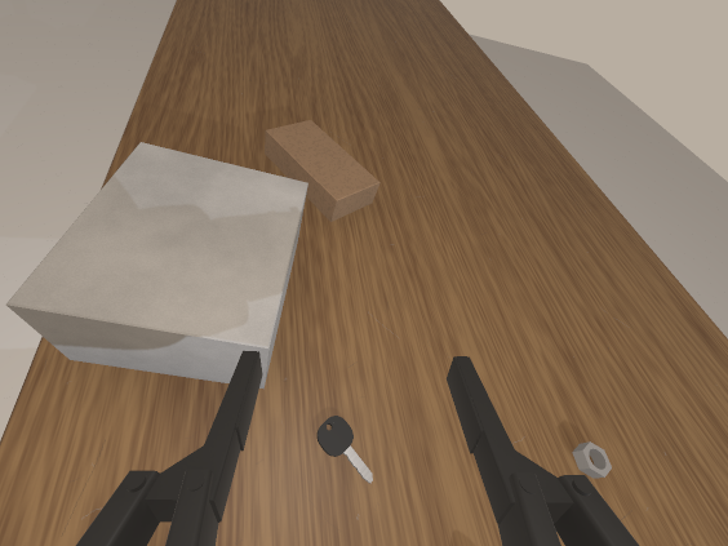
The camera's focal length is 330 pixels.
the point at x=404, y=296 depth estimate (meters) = 0.293
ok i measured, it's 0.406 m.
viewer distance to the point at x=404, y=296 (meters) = 0.406
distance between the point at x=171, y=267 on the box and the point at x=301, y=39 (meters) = 0.758
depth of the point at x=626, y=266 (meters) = 0.575
